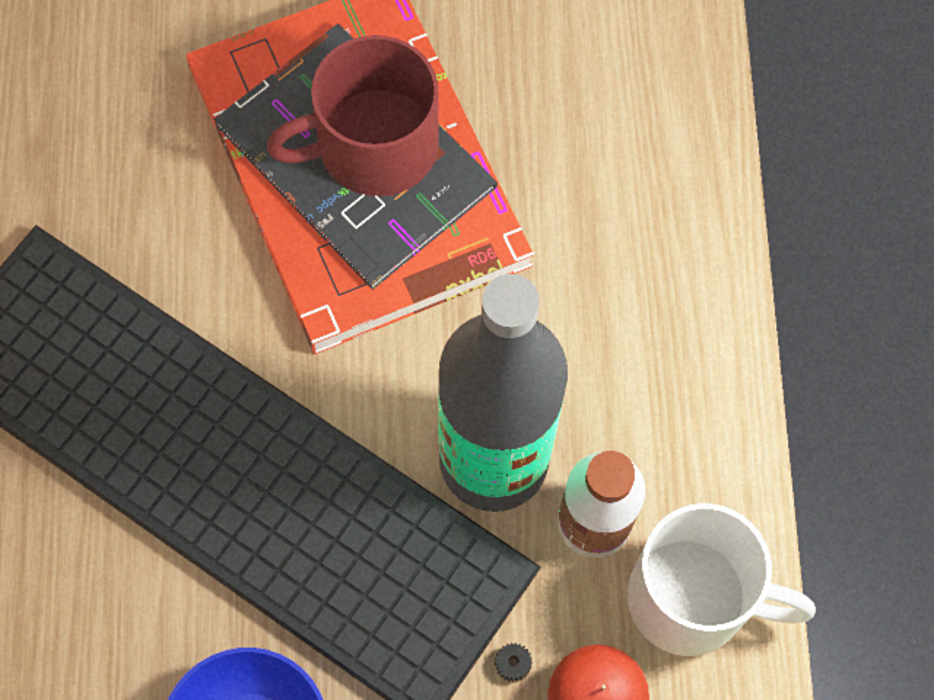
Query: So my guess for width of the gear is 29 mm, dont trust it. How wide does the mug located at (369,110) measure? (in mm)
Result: That'd be about 93 mm.
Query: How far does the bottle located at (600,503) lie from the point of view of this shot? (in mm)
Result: It's about 1059 mm away.
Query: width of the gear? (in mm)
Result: 24 mm, roughly.
